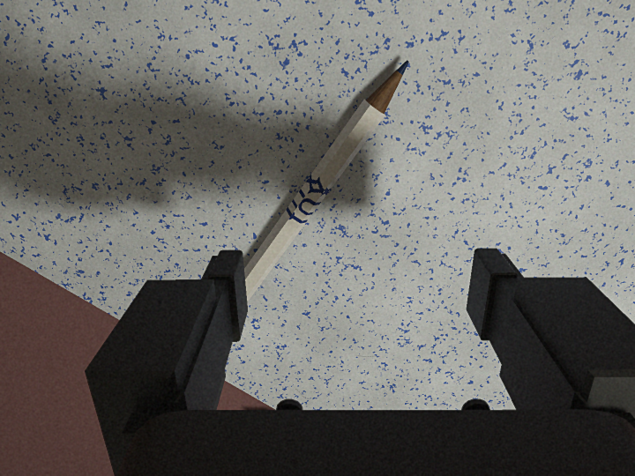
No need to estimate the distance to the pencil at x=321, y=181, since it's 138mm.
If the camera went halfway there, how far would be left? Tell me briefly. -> Going by the figure you gave, it's 69mm.
